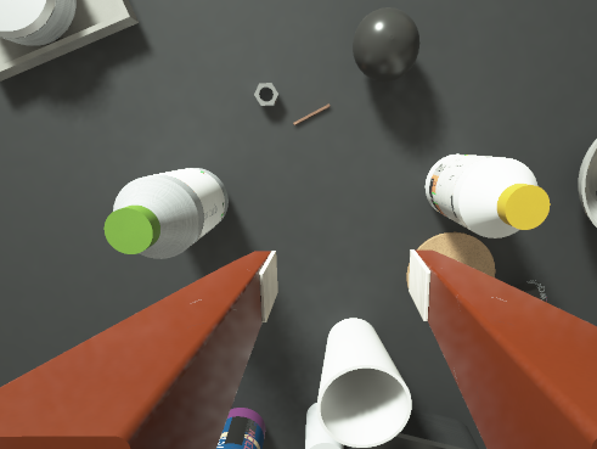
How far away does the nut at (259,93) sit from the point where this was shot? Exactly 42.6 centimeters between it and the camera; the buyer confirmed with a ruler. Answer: 42.6 centimeters
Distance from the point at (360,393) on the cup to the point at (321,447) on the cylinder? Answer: around 7.4 centimeters
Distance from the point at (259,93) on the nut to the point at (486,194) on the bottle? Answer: around 25.1 centimeters
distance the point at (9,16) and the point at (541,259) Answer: around 60.6 centimeters
